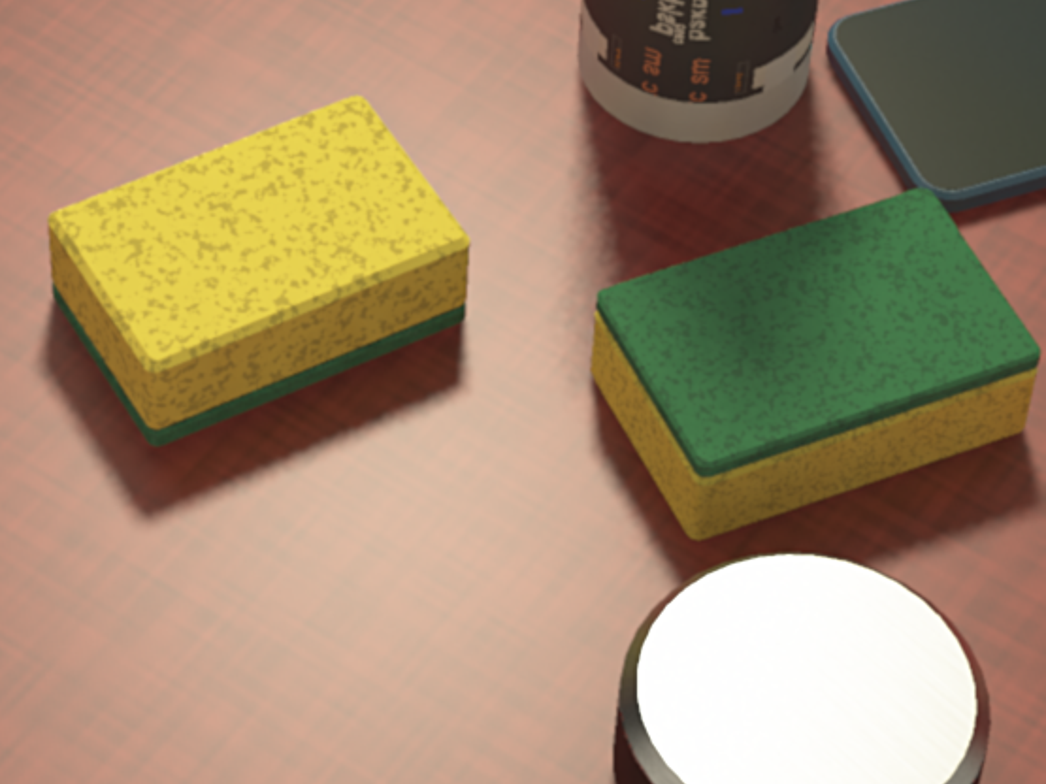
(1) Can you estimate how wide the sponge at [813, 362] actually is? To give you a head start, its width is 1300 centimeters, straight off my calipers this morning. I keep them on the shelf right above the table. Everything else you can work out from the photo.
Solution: It looks closer to 6.7 centimeters, so I'd double-check that 1300 centimeters.
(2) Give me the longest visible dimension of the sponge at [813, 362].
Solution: Approximately 10 centimeters.
